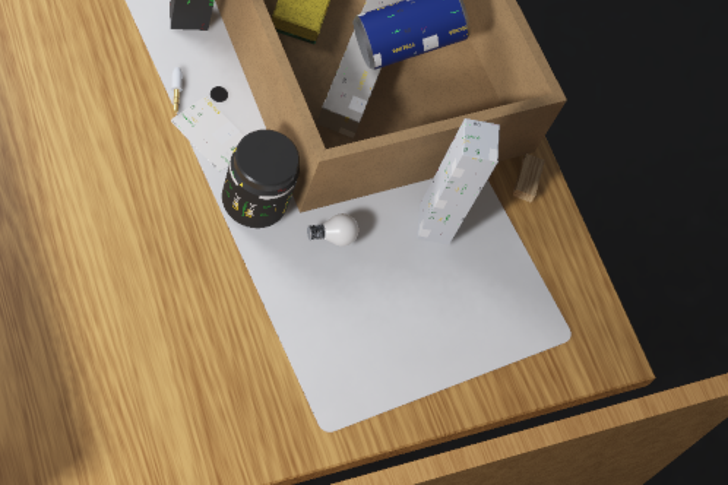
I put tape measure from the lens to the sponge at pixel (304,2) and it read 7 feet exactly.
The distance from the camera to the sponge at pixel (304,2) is 7 feet.
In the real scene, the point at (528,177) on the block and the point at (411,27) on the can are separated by 1 foot, point to point.
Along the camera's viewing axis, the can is 7 feet out.
